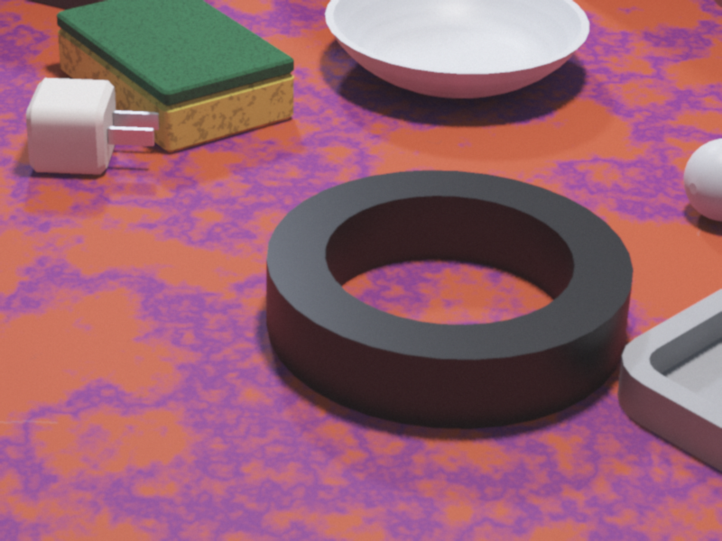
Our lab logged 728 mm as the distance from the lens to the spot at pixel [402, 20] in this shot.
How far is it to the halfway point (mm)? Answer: Going by the figure you gave, it's 364 mm.
